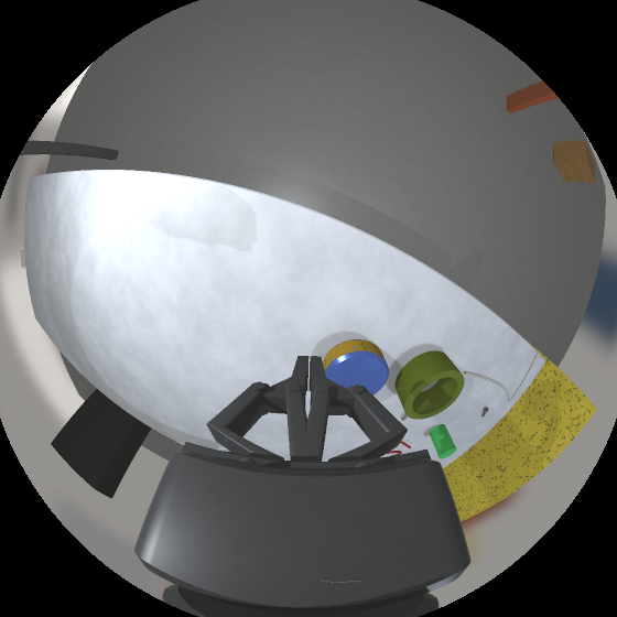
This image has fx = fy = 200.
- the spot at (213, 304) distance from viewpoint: 0.24 metres.
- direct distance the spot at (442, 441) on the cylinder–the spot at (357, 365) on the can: 0.32 metres.
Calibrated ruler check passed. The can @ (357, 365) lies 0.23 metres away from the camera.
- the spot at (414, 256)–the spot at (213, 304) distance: 1.19 metres.
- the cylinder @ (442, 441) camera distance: 0.3 metres.
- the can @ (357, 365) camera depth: 0.23 metres.
